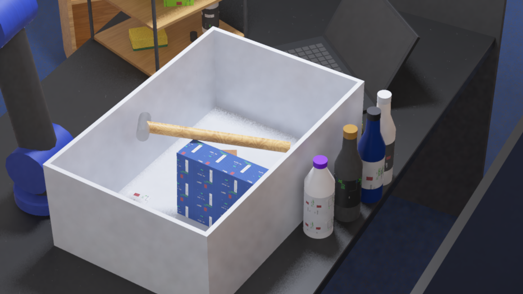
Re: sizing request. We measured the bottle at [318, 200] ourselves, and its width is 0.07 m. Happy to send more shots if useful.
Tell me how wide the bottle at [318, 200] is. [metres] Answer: 0.07 m
